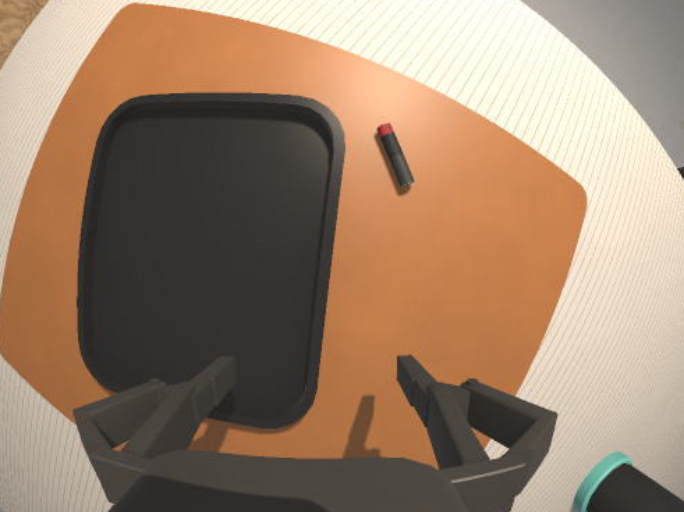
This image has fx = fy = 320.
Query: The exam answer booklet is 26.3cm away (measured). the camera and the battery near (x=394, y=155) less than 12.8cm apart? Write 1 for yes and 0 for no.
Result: 0
